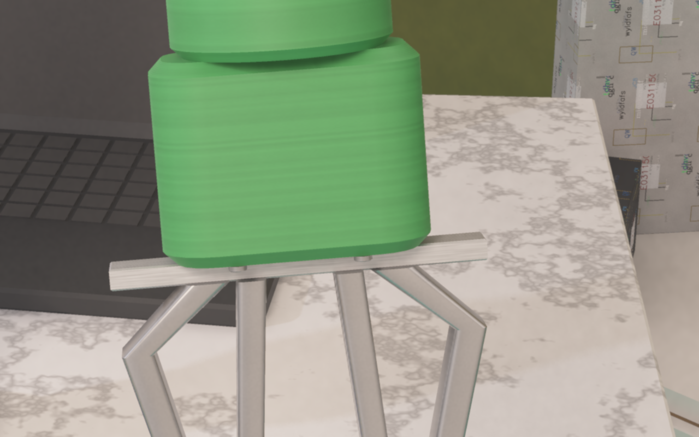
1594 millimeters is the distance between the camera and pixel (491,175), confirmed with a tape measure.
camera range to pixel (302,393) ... 1316 millimeters
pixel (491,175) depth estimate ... 1594 millimeters
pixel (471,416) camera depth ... 1297 millimeters
